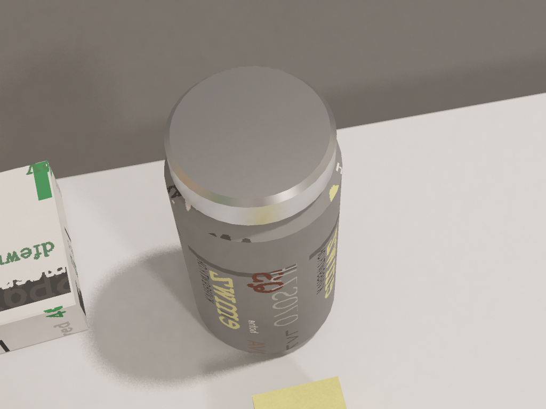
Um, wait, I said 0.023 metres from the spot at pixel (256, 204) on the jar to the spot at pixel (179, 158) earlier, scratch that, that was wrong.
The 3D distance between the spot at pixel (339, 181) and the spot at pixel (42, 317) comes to 0.143 metres.
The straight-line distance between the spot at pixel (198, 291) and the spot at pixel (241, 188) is 0.085 metres.
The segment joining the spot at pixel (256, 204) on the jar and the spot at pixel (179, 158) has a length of 0.029 metres.
